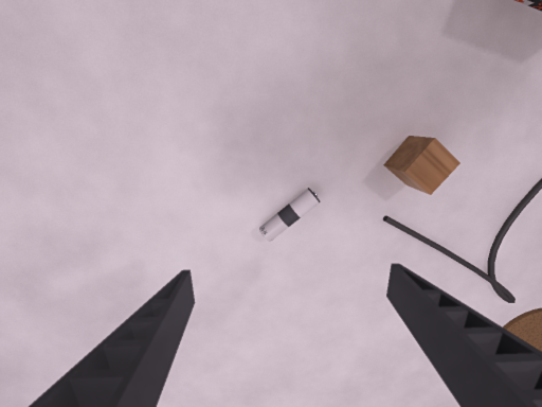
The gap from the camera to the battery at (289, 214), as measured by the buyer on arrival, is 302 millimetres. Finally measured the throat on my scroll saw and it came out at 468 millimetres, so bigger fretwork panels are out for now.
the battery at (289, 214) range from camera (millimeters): 302
